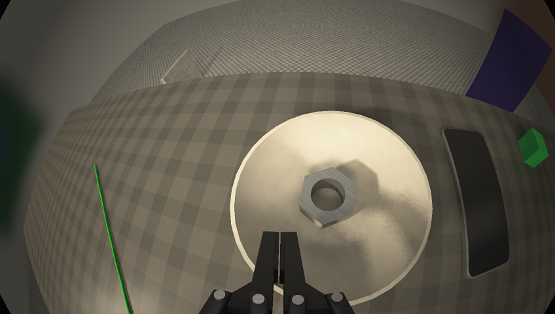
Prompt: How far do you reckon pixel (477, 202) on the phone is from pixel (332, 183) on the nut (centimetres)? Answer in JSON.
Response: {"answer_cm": 15.5}

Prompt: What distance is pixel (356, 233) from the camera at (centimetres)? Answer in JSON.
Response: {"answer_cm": 13.1}

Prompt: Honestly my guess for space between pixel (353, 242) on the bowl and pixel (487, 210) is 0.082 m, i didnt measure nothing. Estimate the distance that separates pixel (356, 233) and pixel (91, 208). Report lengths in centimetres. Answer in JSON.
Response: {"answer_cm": 35.3}

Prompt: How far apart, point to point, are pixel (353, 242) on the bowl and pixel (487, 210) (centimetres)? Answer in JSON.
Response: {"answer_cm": 15.1}

